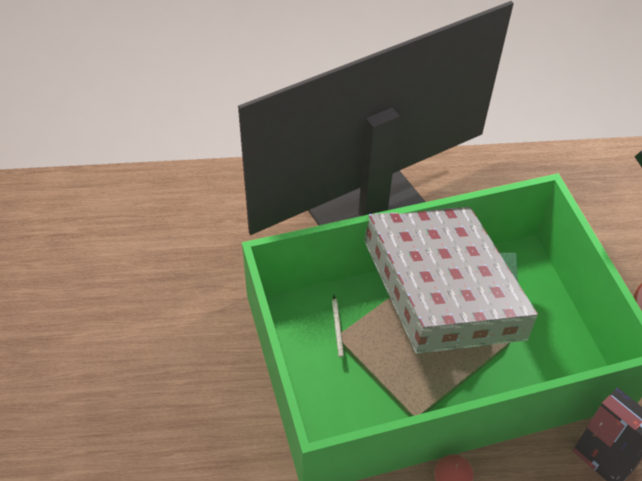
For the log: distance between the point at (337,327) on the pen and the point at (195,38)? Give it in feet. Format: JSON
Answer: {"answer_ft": 5.8}
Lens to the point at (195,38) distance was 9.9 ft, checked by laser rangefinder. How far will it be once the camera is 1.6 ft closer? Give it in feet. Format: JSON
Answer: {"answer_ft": 8.3}
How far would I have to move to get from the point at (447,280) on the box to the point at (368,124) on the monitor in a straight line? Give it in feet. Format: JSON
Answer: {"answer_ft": 1}
